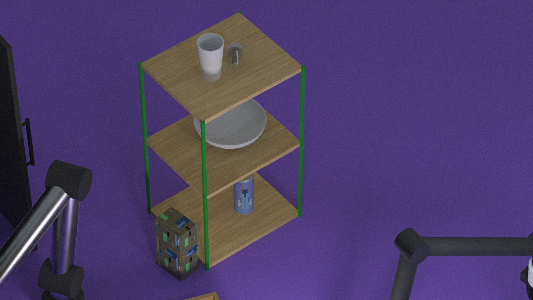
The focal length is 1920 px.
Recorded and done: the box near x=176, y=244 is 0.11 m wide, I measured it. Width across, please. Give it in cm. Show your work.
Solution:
Actual size: about 11.0 cm (from the question)
There's nothing to calculate: the width is 11.0 cm.
